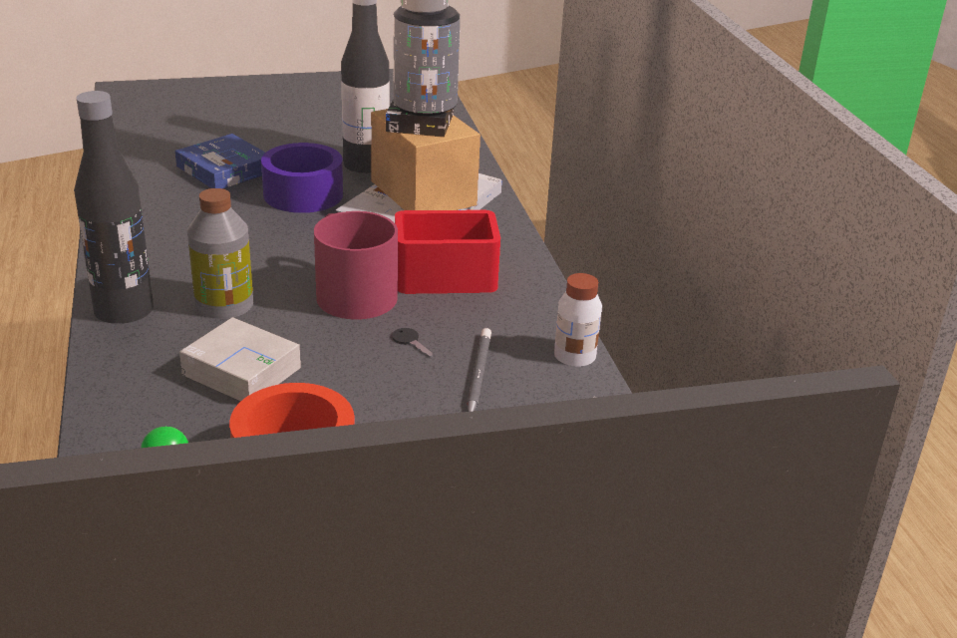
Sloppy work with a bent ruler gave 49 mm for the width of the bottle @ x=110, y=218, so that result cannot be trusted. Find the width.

59 mm

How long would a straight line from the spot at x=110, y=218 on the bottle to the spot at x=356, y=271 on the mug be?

242 mm

